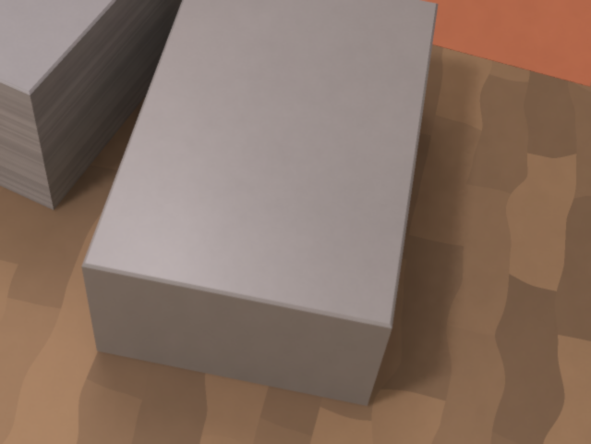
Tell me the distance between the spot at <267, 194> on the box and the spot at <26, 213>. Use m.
Around 0.097 metres.

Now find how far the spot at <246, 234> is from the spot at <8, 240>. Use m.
Around 0.097 metres.

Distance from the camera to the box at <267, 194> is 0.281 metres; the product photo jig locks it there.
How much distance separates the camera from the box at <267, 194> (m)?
0.281 metres.

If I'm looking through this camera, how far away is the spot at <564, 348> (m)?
Around 0.316 metres.

